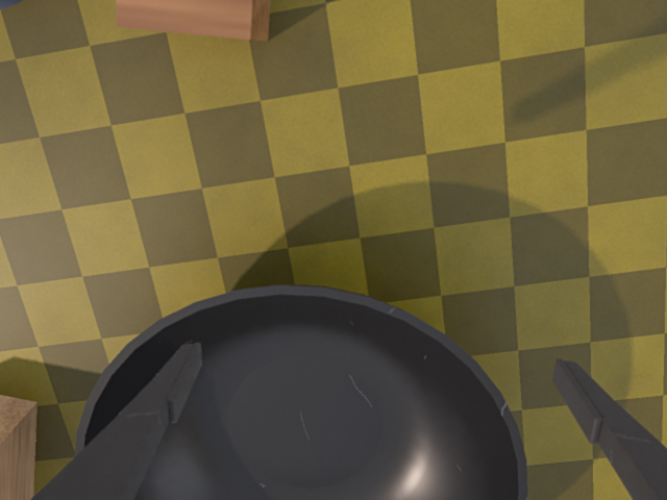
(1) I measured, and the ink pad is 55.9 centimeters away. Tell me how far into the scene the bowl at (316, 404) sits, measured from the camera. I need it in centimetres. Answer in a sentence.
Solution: The distance from the camera to the bowl at (316, 404) is 23.8 centimeters.
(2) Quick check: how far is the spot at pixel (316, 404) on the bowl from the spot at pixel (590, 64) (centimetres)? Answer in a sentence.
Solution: The segment joining the spot at pixel (316, 404) on the bowl and the spot at pixel (590, 64) has a length of 15.9 centimeters.
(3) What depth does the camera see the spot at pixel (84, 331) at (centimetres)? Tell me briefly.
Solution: The spot at pixel (84, 331) sits 23.5 centimeters from the camera.
